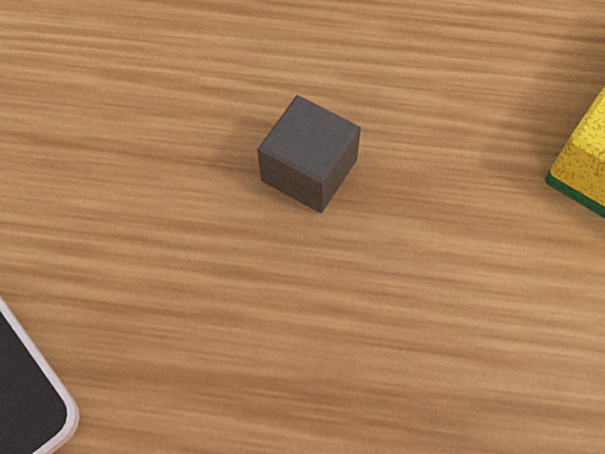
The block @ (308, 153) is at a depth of 26.3 centimeters.
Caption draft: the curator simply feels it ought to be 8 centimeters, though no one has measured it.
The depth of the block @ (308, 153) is 26.3 centimeters.
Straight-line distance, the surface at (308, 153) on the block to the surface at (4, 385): 13 centimeters.
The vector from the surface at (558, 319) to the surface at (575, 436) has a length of 4.1 centimeters.
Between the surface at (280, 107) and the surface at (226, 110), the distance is 2.2 centimeters.
